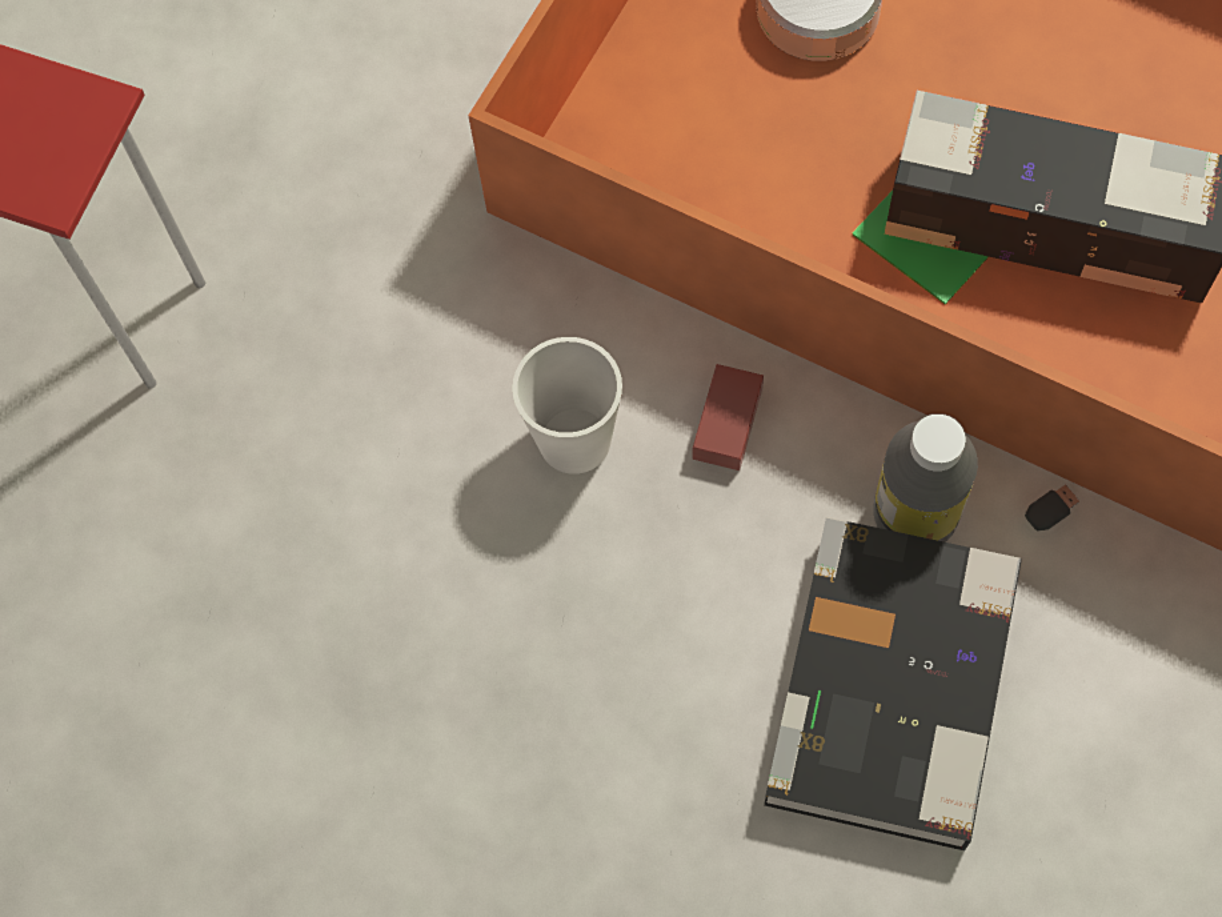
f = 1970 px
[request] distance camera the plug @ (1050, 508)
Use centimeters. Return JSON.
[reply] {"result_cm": 122.4}
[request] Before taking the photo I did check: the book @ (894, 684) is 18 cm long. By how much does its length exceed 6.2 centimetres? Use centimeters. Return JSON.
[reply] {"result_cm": 11.8}
